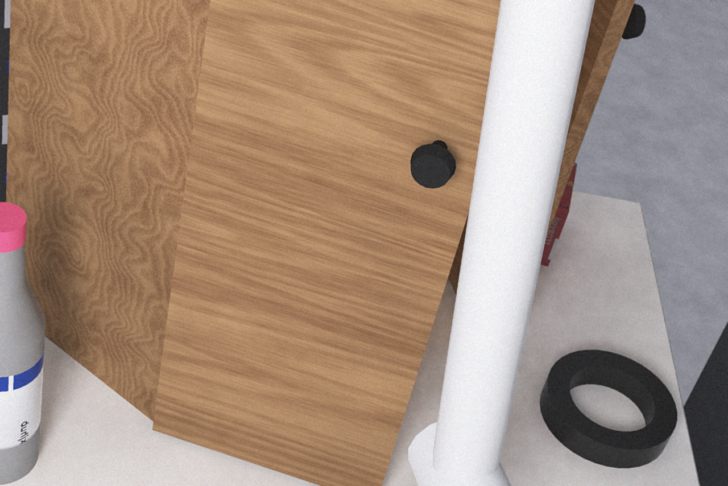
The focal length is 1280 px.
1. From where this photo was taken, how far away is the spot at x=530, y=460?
around 41.7 inches
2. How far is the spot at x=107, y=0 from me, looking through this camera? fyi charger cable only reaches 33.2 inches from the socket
around 32.6 inches
